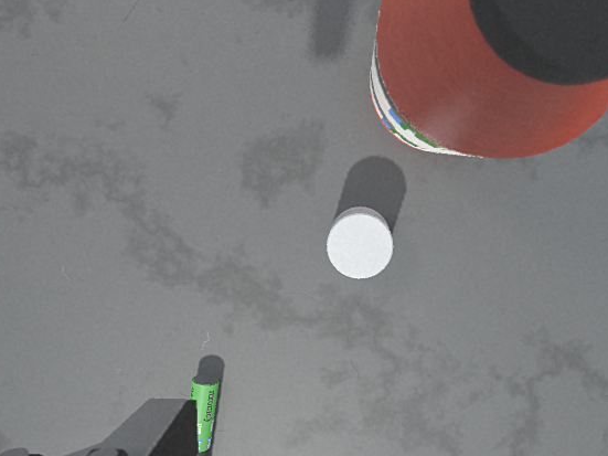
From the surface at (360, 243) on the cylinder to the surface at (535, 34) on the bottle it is 147mm.
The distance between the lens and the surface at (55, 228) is 248mm.
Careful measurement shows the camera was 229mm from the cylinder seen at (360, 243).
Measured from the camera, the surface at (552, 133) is 115mm away.
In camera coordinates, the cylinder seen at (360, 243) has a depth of 229mm.
